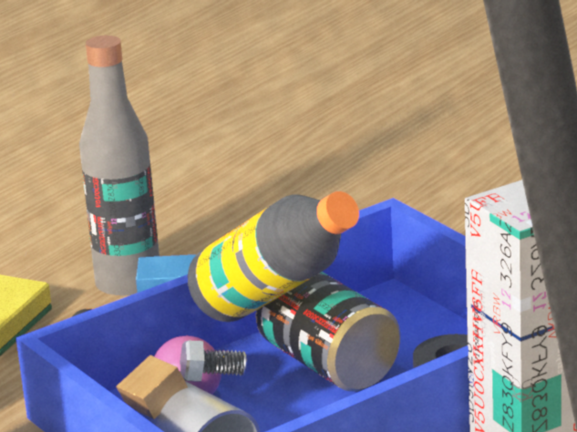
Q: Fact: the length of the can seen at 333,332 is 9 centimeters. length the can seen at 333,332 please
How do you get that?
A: Real size ≈ 9.0 cm, as given
So the length is 9.0 cm.
